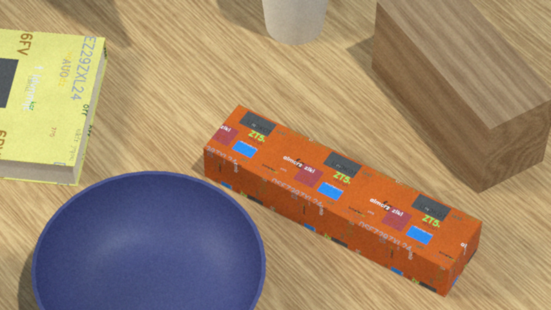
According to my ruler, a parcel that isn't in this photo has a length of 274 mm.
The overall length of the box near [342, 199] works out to 209 mm.
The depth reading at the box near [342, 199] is 1176 mm.
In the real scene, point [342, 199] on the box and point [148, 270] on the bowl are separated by 149 mm, point to point.
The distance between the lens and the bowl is 1191 mm.
